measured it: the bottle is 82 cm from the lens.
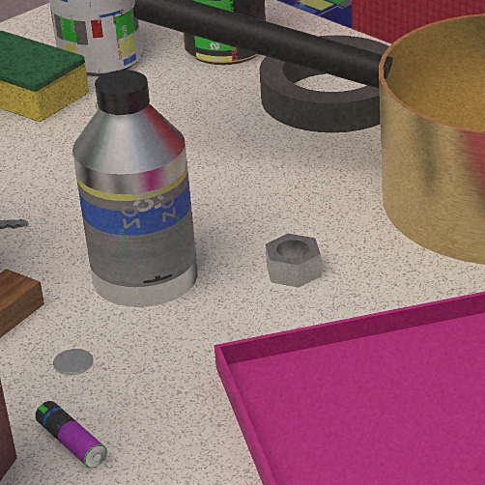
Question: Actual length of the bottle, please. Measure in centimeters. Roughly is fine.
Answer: about 14 cm

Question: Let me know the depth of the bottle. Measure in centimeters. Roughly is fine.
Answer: 82 cm

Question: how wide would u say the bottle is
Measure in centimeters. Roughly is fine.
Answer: about 6 cm

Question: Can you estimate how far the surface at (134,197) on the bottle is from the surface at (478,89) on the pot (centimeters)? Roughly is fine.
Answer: about 29 cm

